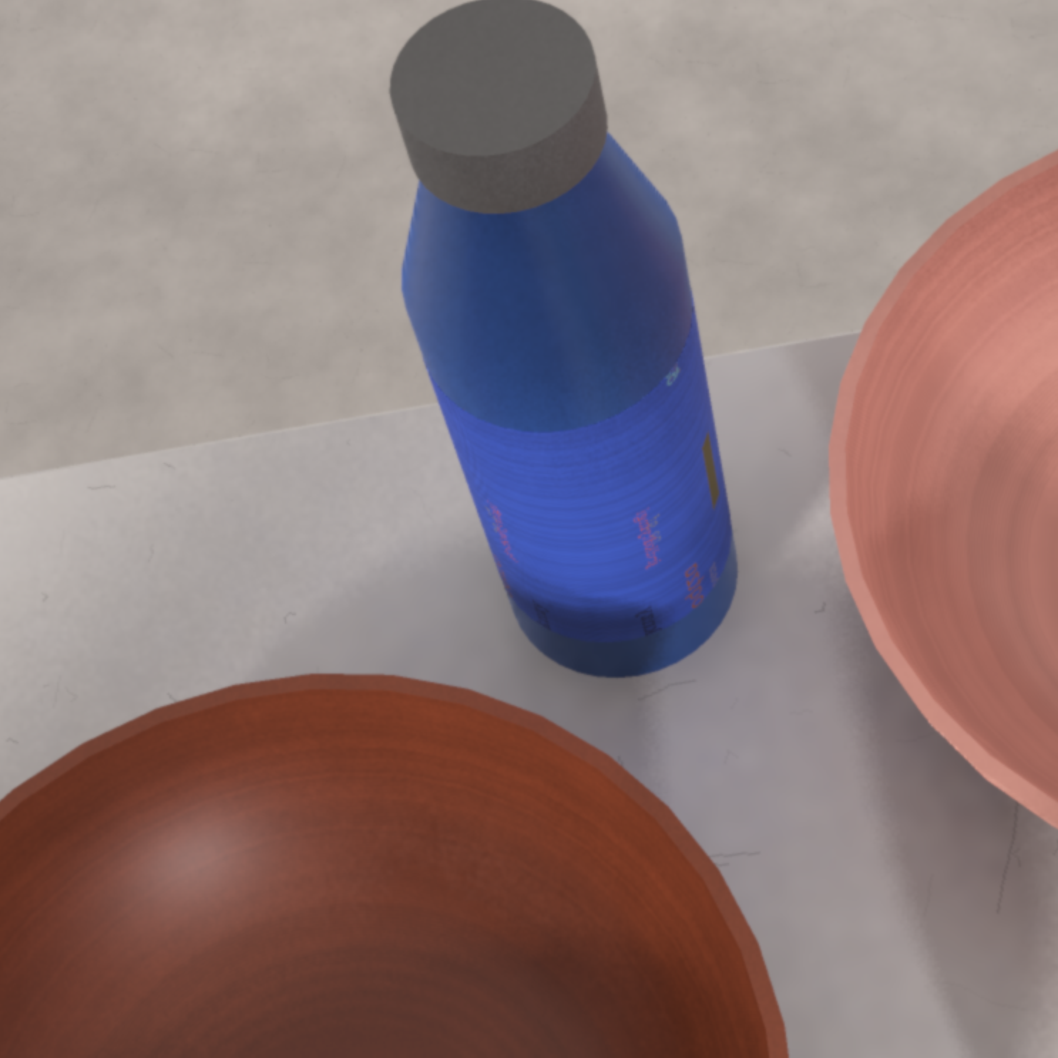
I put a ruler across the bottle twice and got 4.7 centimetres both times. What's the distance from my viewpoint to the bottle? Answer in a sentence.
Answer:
The distance from the camera to the bottle is 37.3 centimetres.
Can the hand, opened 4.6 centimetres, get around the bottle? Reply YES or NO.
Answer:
NO.
